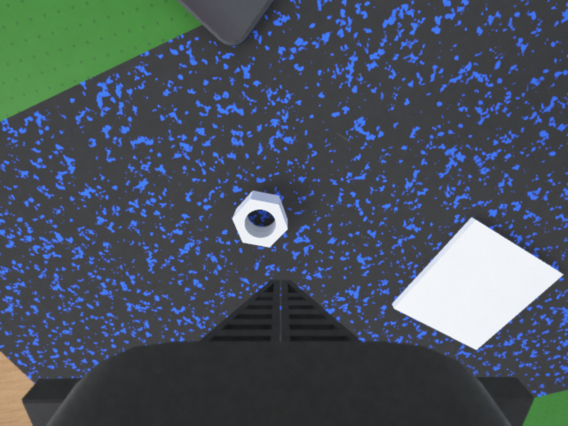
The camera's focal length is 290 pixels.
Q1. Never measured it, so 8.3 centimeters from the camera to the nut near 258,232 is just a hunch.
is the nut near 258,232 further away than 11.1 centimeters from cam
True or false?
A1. true

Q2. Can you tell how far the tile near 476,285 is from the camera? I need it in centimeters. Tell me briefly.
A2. I'd estimate 22.7 centimeters.

